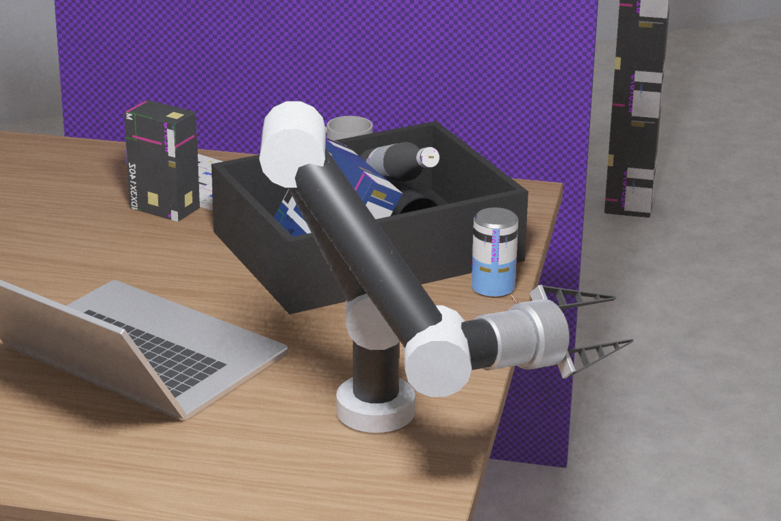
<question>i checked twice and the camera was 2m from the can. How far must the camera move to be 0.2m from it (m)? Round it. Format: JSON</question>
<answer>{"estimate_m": 1.8}</answer>
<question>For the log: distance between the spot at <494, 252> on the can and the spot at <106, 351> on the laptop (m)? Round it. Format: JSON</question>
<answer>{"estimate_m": 0.5}</answer>
